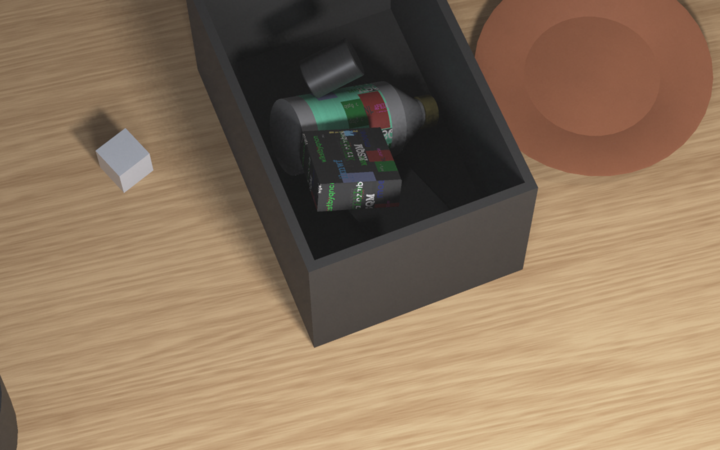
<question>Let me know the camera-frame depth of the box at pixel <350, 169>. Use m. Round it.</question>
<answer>1.6</answer>
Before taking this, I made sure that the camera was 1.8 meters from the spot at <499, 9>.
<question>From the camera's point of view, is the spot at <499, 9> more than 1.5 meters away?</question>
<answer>Yes.</answer>
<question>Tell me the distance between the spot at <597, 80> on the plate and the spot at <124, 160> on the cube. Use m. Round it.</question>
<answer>0.4</answer>
